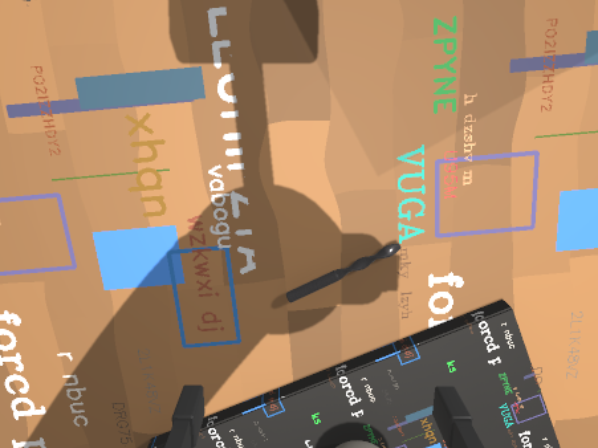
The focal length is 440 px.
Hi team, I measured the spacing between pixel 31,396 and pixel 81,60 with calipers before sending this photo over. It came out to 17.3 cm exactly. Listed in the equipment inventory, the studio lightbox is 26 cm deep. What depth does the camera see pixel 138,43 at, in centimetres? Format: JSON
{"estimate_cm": 18.2}
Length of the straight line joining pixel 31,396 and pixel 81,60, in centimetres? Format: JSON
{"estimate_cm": 17.3}
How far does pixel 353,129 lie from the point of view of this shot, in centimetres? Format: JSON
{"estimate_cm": 19.5}
